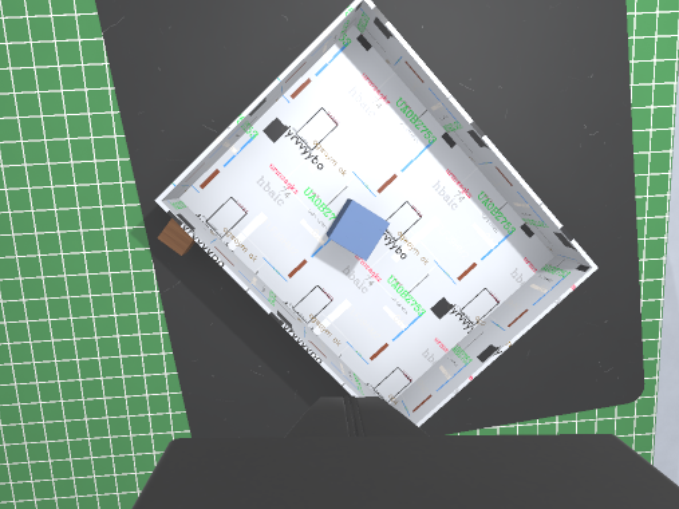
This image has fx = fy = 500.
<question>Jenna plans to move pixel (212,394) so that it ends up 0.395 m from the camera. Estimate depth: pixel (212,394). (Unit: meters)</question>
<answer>0.464 m.</answer>
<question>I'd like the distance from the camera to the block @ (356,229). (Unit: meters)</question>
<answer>0.413 m.</answer>
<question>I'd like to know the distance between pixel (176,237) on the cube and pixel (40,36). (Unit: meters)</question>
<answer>0.201 m.</answer>
